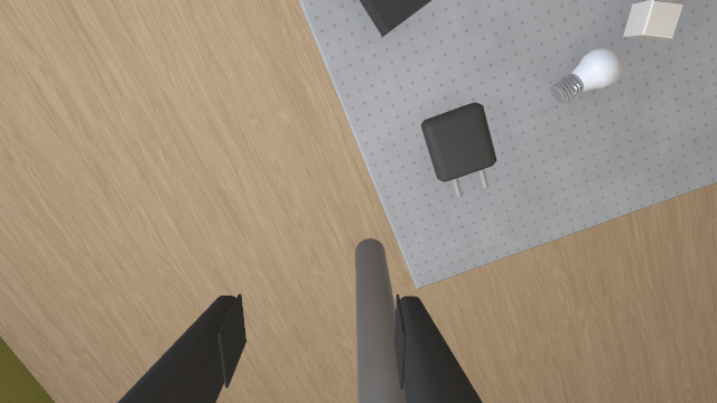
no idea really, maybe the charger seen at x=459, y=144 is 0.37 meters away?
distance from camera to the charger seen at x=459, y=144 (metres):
0.26
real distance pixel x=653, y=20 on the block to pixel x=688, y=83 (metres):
0.062
